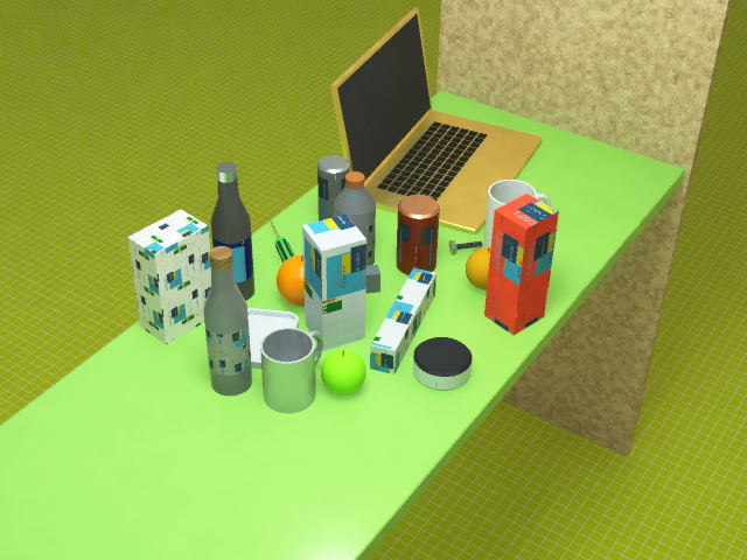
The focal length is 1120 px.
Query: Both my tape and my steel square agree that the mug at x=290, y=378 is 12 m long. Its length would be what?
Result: I think there's been a mix-up: it looks like 12 cm, not 12 m.
